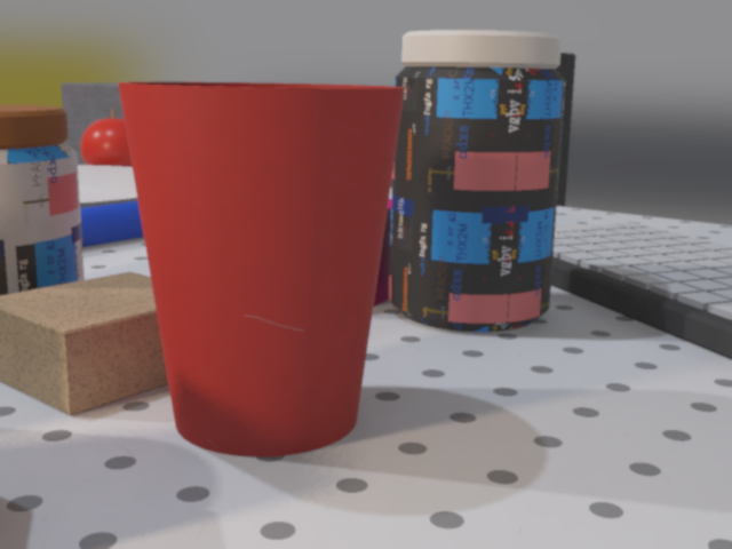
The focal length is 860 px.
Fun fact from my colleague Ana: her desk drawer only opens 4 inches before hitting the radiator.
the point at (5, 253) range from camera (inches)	14
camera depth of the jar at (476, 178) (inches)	14
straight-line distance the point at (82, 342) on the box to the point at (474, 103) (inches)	7
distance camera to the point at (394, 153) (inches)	10
